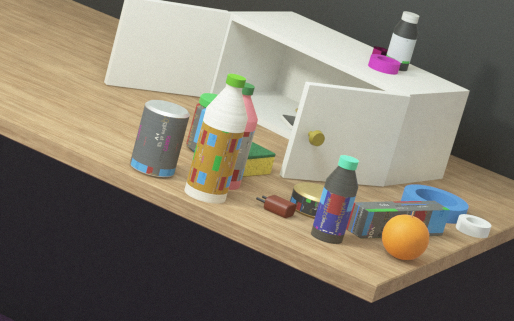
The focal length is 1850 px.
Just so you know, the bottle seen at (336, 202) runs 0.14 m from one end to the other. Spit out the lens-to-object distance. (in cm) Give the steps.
True size = 14.0 cm (as stated)
Edge pixels: (325, 242), (350, 156)
Apparent size = √((350 - 325)² + (242 - 156)²) = 90 px
Depth = focal length · true size / apparent size = 1850 · 14.0 / 90 = 287.8 cm
